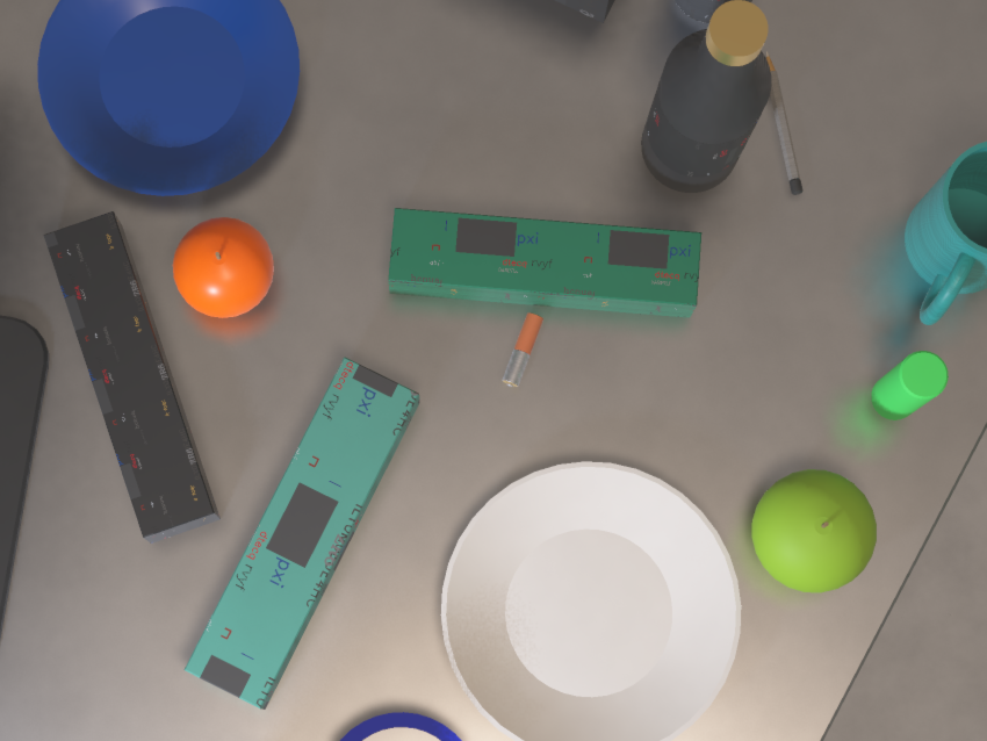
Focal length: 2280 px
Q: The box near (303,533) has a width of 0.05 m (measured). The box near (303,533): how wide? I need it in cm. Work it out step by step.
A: Actual span = 5.0 cm (as stated)
No estimate is needed, so the answer is 5.0 cm.
